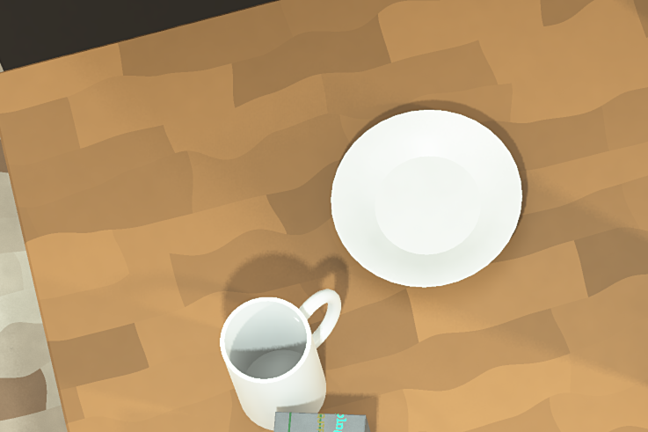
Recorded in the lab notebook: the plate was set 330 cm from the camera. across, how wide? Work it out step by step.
Distance ≈ 330.0 cm (given)
Opposite edges: (331, 198), (521, 198)
Size in pixels = 521 − 331 = 190 px
Focal length ≈ 3710 px
True size = distance × size in pixels ÷ focal length = 330.0 × 190 ÷ 3710 = 16.9 cm
